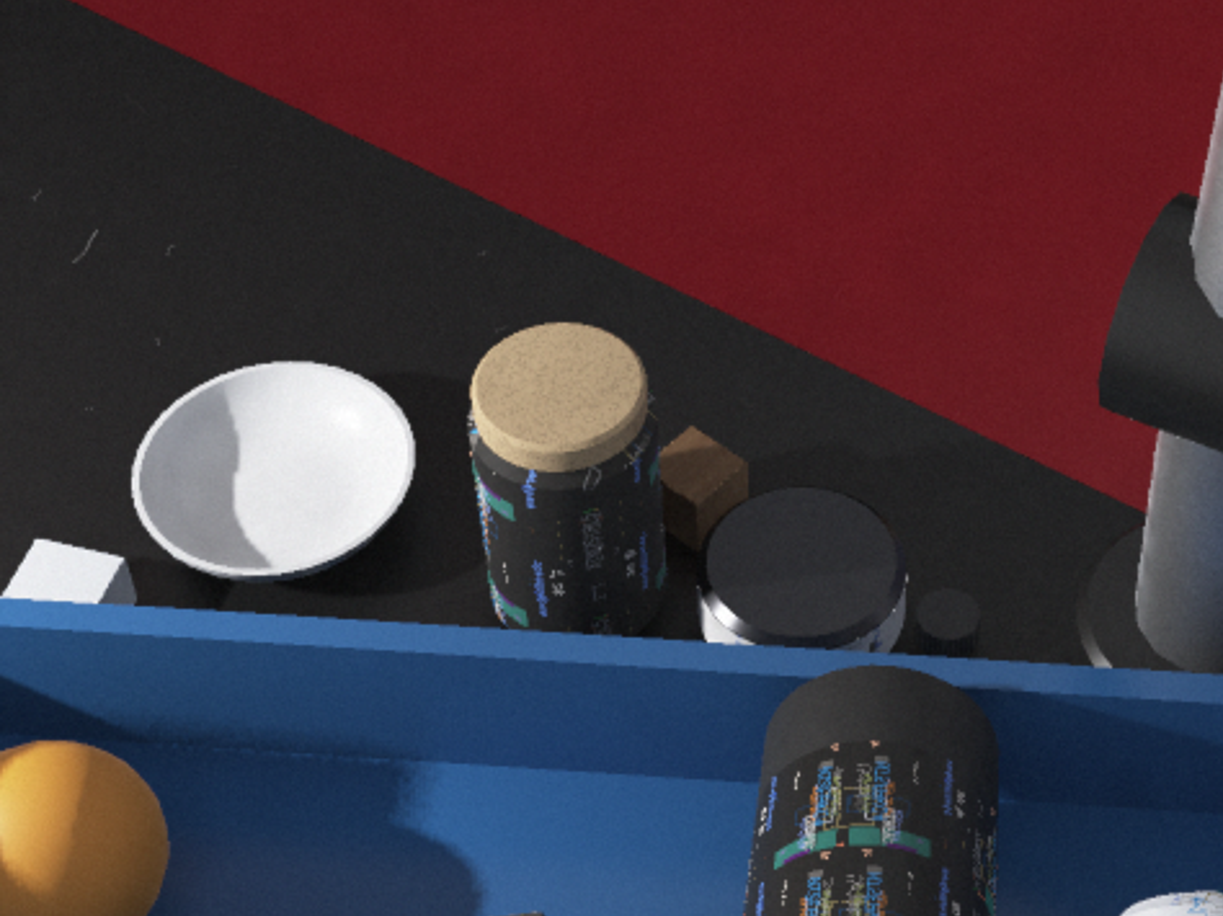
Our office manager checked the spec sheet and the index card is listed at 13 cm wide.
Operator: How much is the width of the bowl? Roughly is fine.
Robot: The span of the bowl from edge to edge is 12 cm.
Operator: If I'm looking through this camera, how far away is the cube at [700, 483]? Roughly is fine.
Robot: In camera coordinates, the cube at [700, 483] has a depth of 113 cm.
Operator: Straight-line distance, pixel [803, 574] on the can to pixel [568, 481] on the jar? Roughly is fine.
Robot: The vector from pixel [803, 574] on the can to pixel [568, 481] on the jar has a length of 12 cm.
